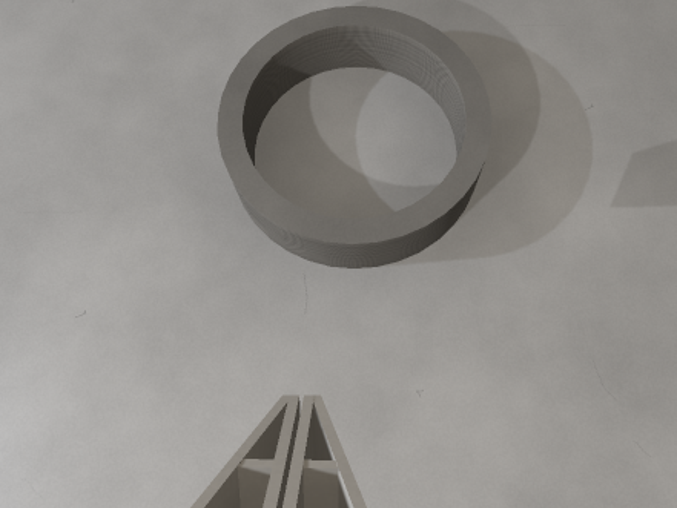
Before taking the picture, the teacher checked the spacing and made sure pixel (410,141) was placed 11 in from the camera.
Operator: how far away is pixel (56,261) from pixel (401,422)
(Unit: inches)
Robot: Roughly 6.3 in
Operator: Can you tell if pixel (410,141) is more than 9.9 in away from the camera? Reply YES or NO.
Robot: YES
